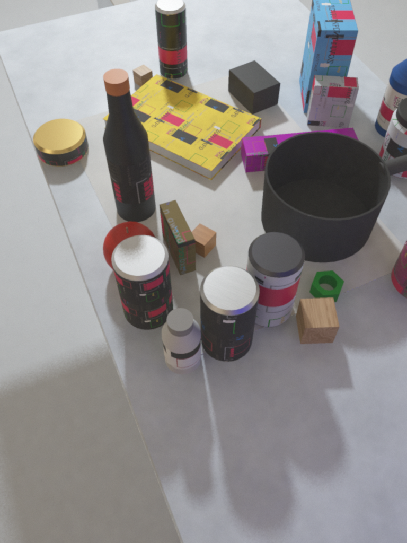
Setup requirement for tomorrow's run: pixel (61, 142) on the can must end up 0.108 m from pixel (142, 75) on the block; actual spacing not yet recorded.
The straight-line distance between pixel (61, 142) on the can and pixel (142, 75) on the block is 0.224 m.
